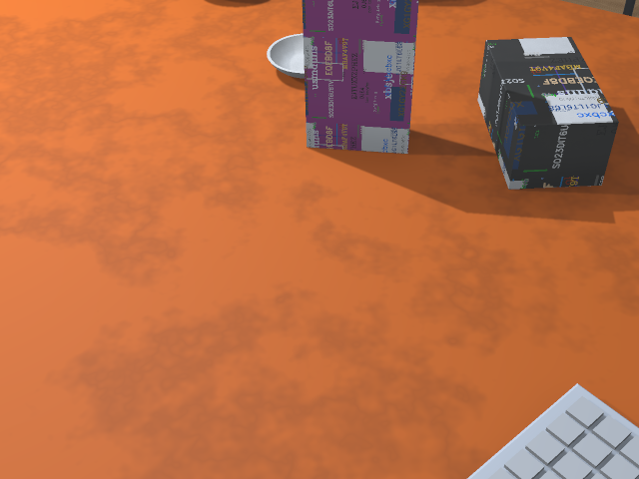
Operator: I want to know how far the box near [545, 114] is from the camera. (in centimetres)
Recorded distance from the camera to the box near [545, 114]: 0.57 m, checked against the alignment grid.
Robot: 57 cm
